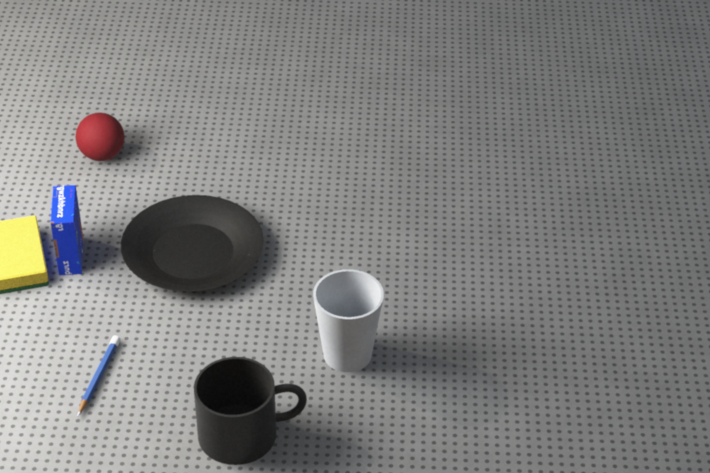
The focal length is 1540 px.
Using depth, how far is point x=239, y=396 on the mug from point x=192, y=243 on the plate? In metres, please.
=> 0.29
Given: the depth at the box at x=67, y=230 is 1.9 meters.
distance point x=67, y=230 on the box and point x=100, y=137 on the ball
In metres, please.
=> 0.21
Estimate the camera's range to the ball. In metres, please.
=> 2.07
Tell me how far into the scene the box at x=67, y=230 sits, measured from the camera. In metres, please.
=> 1.9
